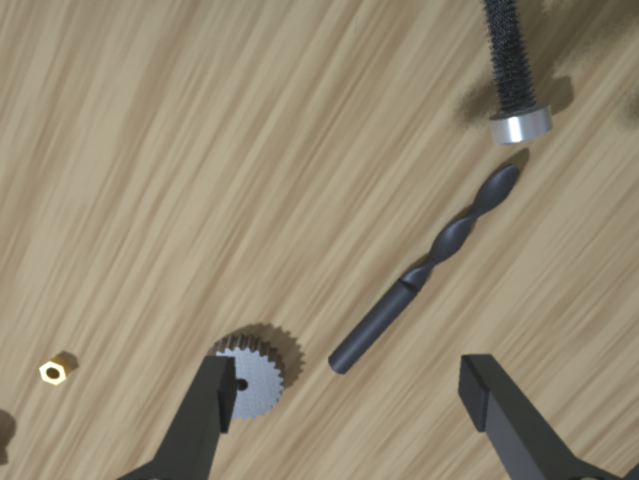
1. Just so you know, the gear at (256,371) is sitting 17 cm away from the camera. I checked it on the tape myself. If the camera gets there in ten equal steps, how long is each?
That comes to 1.7 cm.
